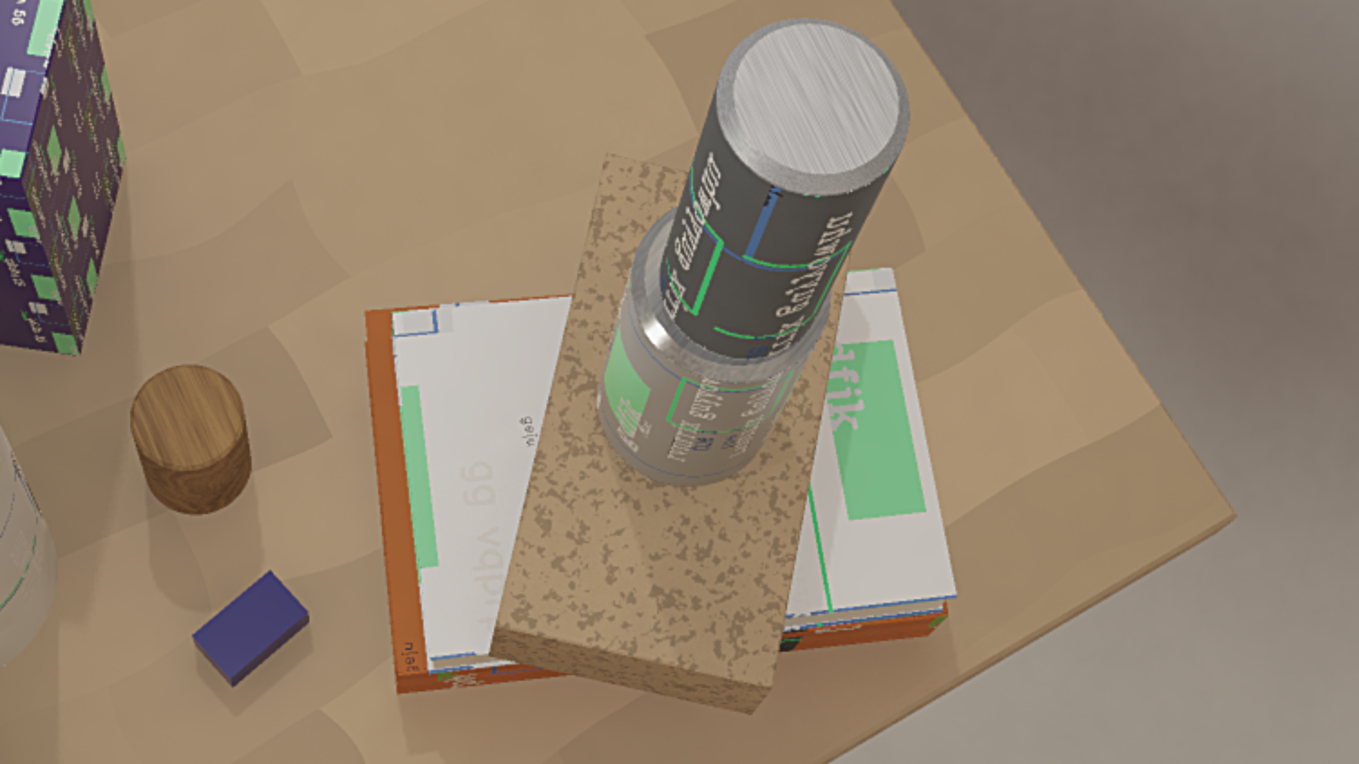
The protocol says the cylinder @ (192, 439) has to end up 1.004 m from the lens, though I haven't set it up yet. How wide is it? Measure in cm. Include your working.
Distance from the camera ~ 84.6 cm
Opposite edges: (140, 455), (244, 424)
Apparent span = sqrt((244 - 140)**2 + (455 - 424)**2) = 109 px
Focal length ~ 2220 px
Actual span = distance from the camera * apparent span / focal length = 84.6 * 109 / 2220 = 4.2 cm
